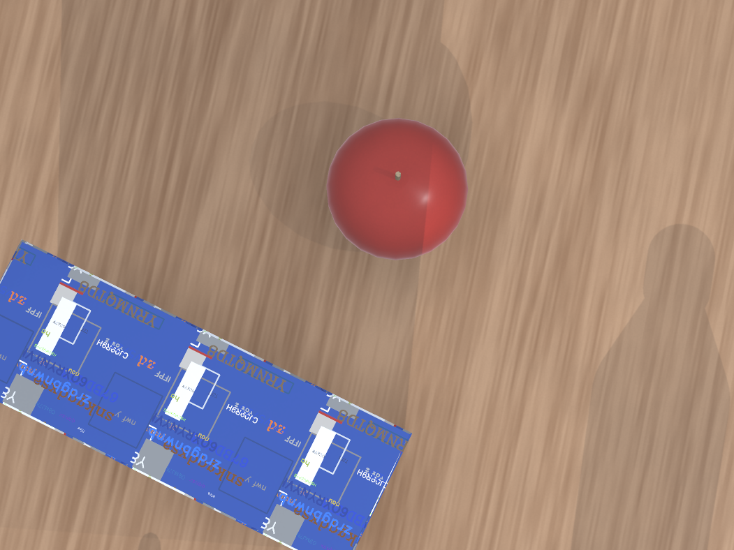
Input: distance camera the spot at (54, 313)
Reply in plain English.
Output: The spot at (54, 313) sits 26 in from the camera.
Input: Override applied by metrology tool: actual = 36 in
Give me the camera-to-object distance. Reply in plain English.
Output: The depth of the spot at (54, 313) is 36 in.
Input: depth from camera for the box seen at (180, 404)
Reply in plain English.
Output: The distance from the camera to the box seen at (180, 404) is 36 in.
